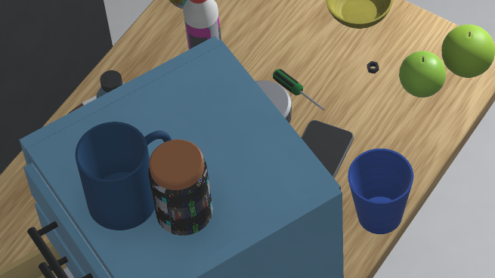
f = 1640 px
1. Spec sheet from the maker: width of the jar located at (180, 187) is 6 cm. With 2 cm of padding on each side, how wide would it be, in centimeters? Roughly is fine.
10
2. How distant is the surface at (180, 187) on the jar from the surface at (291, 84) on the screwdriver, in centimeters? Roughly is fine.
51
